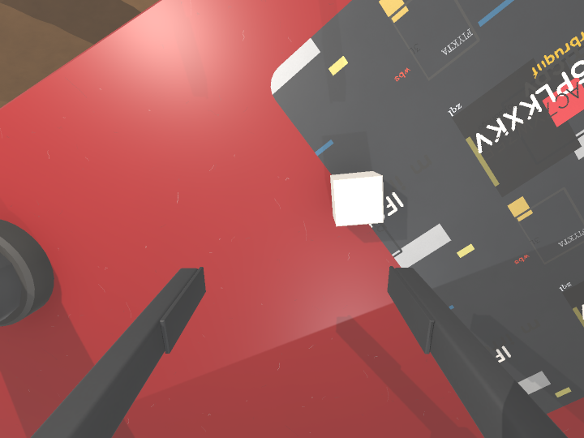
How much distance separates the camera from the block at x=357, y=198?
approximately 172 mm

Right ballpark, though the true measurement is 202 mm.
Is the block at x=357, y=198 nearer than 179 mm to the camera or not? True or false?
false

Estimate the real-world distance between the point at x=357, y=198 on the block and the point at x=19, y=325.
approximately 375 mm

